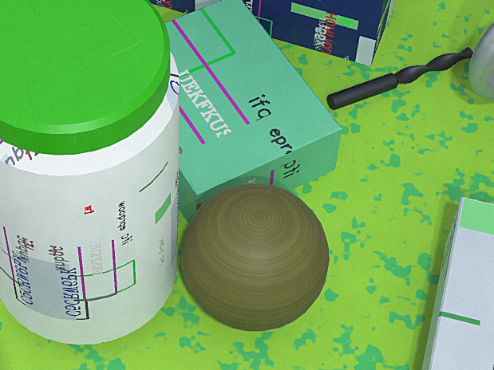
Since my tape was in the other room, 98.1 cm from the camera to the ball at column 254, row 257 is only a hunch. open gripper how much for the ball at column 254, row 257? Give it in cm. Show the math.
Distance ≈ 48.4 cm
Opposite edges: (202, 205), (307, 310)
Apparent span = √((307 - 202)² + (310 - 205)²) = 148 px
Focal length ≈ 1290 px
Real span = distance · apparent span / focal length = 48.4 · 148 / 1290 = 5.6 cm
